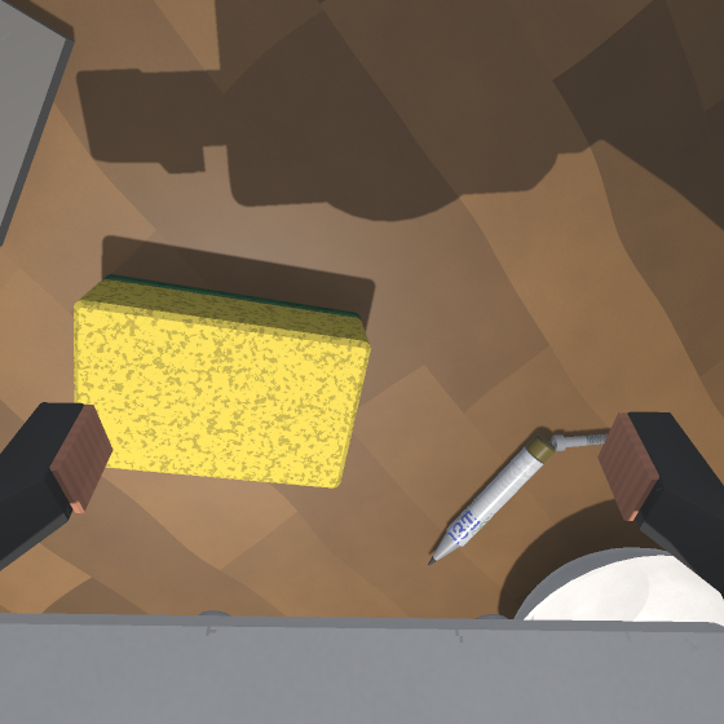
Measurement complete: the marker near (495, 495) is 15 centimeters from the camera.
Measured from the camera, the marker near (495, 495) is 15 centimeters away.
